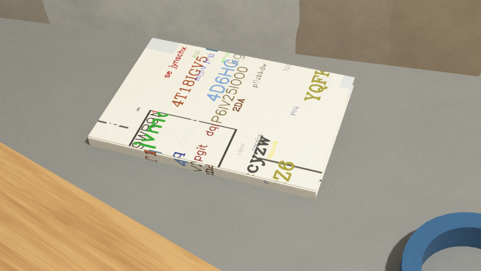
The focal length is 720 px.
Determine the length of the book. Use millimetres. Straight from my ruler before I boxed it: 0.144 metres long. 144 mm
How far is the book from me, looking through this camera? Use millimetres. about 445 mm
